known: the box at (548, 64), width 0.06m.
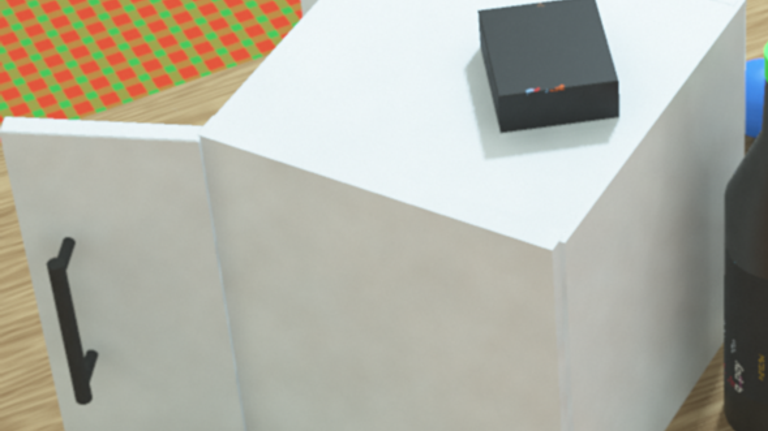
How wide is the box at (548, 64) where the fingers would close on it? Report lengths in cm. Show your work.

True size ≈ 6.0 cm (given)
No estimate is needed, so the answer is 6.0 cm.
